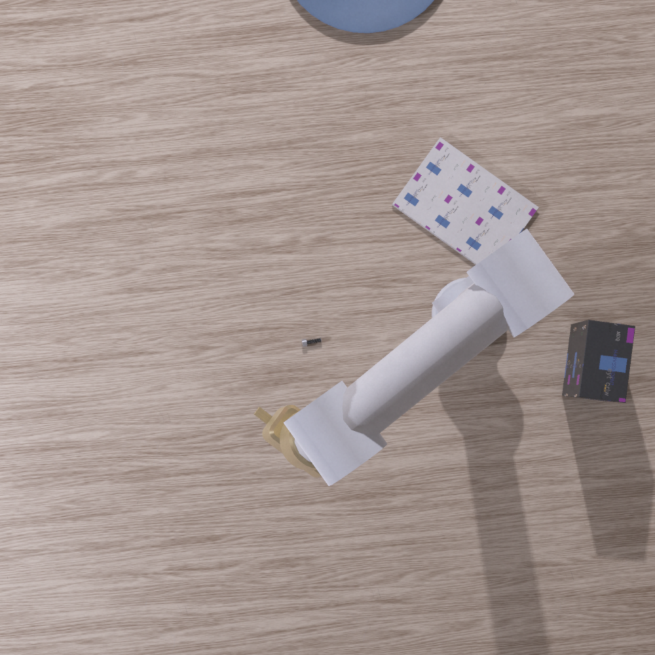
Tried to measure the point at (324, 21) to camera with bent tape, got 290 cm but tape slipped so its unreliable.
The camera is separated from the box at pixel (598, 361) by 227 cm.
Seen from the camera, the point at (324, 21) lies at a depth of 246 cm.
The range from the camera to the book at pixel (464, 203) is 245 cm.
